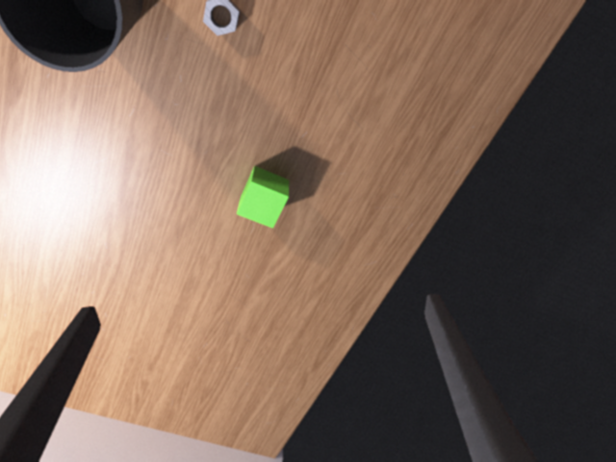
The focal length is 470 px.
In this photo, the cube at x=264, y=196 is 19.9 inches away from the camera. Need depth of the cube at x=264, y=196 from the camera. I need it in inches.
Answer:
19.9 inches
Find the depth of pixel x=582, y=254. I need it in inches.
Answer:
Around 74 inches
